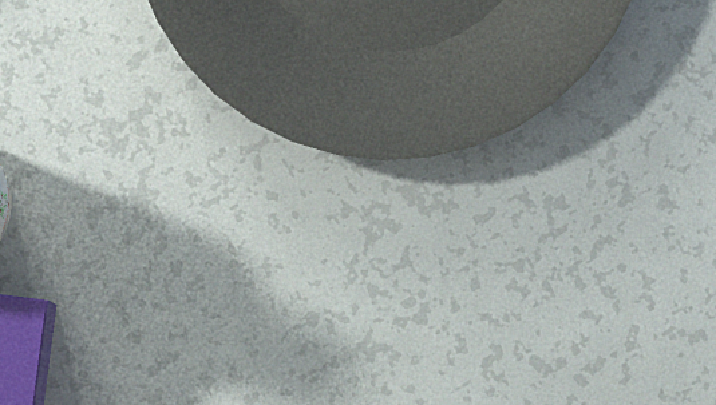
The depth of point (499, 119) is 2.24 meters.
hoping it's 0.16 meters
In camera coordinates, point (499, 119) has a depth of 2.24 meters.
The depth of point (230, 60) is 2.25 meters.
